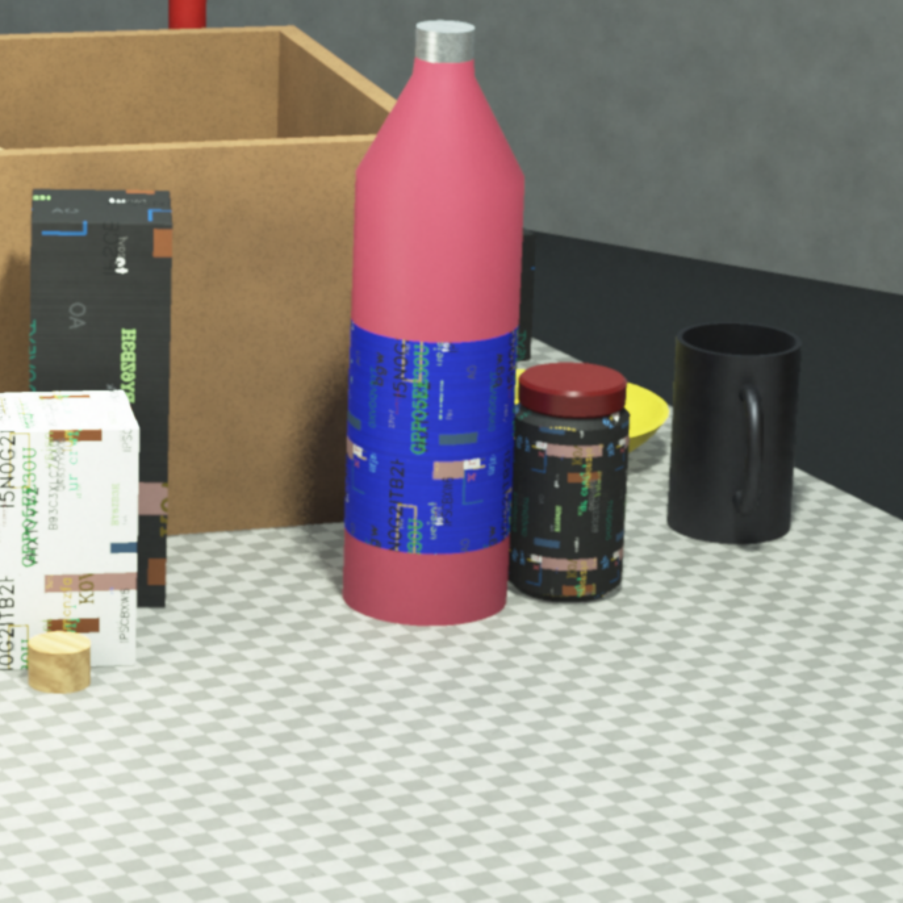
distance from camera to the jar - 2.15m
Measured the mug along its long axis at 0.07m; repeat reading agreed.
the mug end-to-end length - 0.07m
